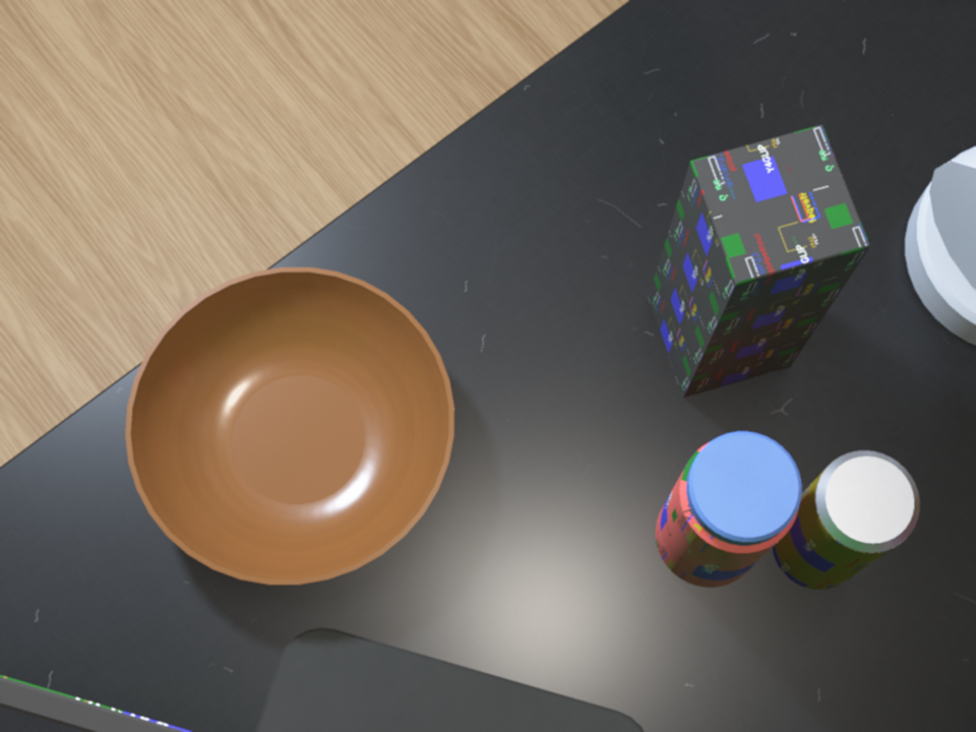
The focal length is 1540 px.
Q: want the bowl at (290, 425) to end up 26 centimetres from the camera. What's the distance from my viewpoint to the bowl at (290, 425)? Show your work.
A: Real size ≈ 18.8 cm
Edges: (126, 425), (453, 425)
Size in pixels = 453 - 126 = 327 px
Depth = focal length × real size / size in pixels = 1540 × 18.8 / 327 = 88.5 cm
